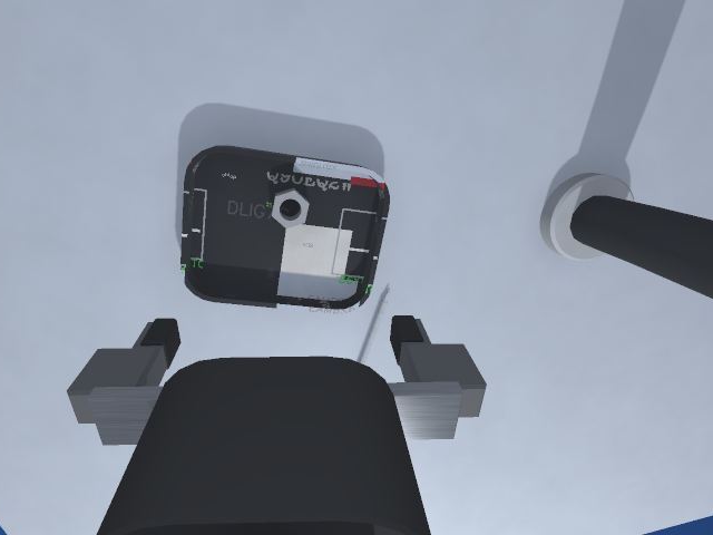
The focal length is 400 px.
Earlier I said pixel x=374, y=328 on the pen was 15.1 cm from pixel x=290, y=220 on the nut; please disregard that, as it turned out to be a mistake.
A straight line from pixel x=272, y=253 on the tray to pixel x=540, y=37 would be 31.8 cm long.
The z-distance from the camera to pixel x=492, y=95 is 38.9 cm.
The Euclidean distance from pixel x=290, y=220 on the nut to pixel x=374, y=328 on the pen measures 15.5 cm.
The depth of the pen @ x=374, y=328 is 44.2 cm.
